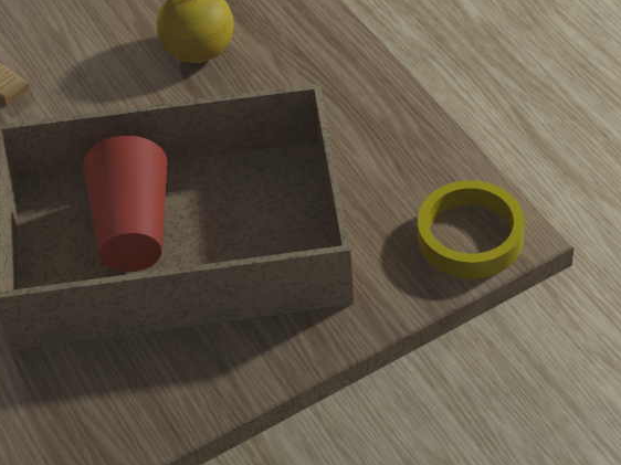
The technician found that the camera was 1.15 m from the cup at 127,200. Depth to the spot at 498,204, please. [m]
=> 1.19
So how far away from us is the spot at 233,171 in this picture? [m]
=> 1.24
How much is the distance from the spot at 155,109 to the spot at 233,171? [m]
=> 0.08
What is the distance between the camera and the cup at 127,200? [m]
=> 1.15
